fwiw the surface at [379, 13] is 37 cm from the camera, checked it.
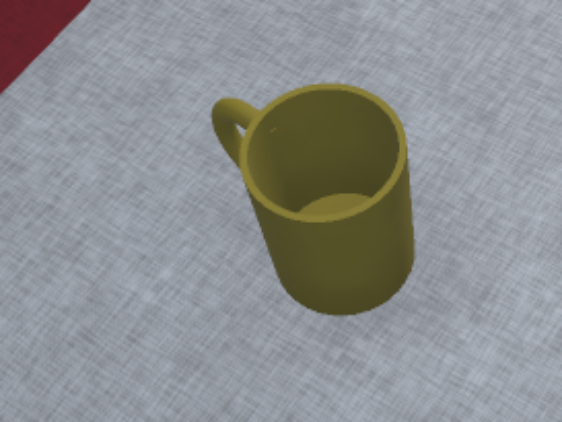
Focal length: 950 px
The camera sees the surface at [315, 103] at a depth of 29 cm.
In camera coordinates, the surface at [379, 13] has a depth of 37 cm.
